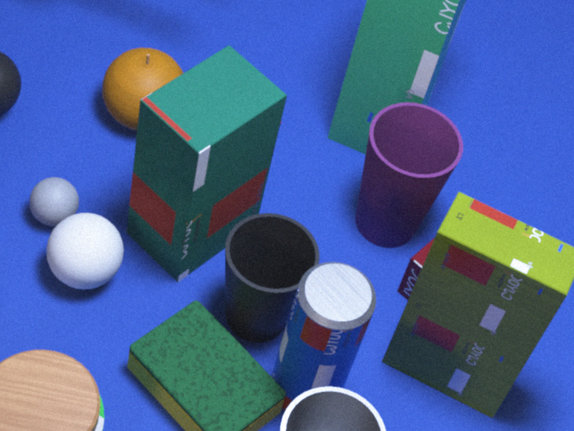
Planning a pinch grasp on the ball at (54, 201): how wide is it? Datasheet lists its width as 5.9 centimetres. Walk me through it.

Actual size ≈ 5.9 cm, as given
There's nothing to calculate: the width is 5.9 cm.
